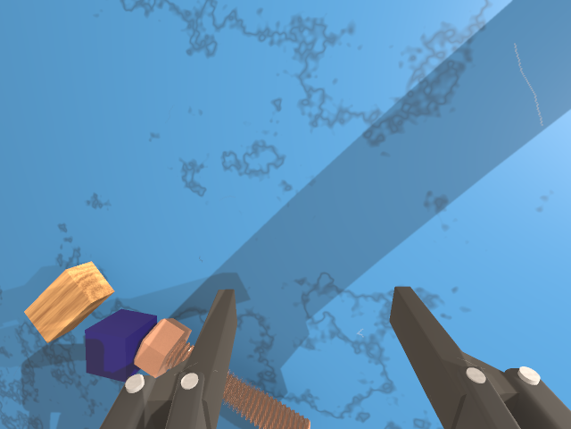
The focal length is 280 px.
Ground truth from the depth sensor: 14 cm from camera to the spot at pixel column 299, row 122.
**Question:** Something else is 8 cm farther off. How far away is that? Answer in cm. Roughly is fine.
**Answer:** 22 cm

